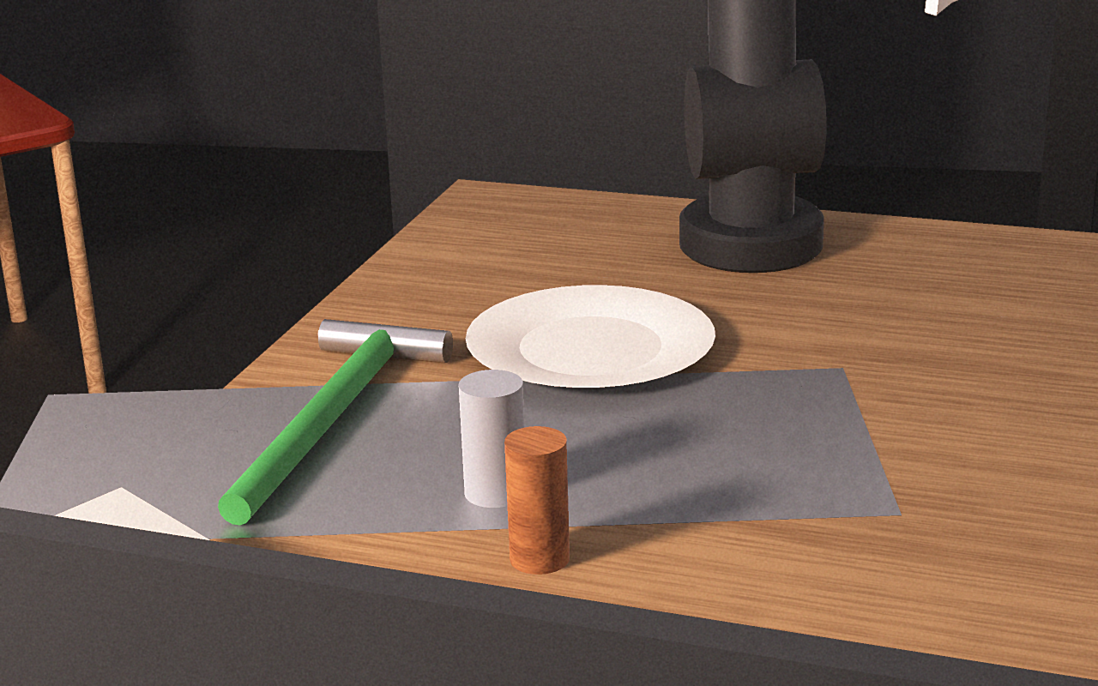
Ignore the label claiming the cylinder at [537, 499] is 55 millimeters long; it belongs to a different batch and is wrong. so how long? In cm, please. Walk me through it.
Depth ≈ 114.9 cm
Edge pixels: (535, 426), (539, 573)
Size in the image = √((539 - 535)² + (573 - 426)²) = 147 px
Focal length ≈ 1760 px
Actual size = depth × size in the image / focal length = 114.9 × 147 / 1760 = 9.6 cm
